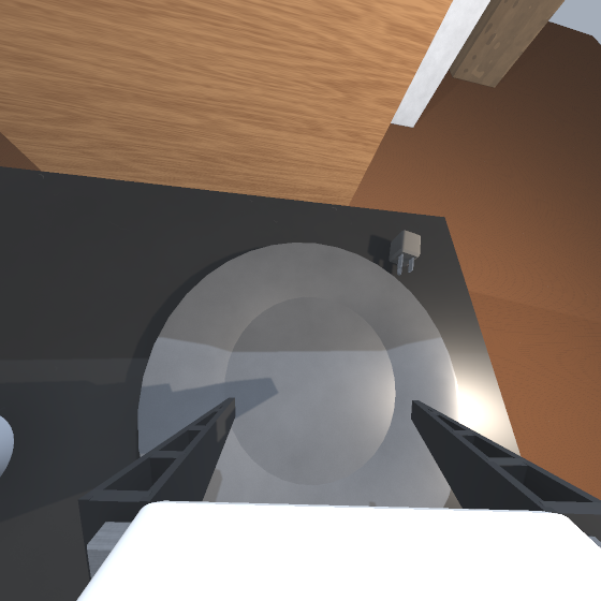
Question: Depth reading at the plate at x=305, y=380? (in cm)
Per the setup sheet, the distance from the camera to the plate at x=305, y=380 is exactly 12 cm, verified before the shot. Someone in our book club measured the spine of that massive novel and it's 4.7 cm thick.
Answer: 12

